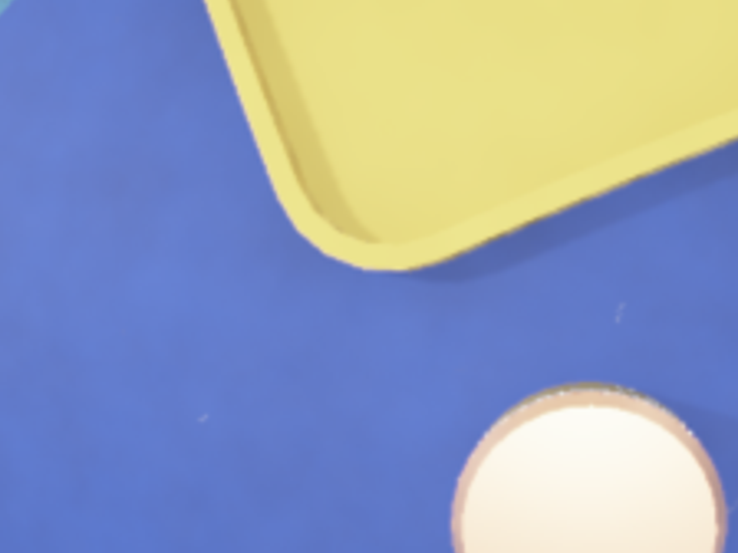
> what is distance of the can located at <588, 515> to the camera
about 20.7 centimeters
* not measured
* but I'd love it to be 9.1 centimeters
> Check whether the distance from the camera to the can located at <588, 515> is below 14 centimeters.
nope
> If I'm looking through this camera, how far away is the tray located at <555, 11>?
about 24.6 centimeters
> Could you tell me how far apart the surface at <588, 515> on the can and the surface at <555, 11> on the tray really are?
about 16.7 centimeters
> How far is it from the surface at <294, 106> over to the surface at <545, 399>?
about 13.7 centimeters
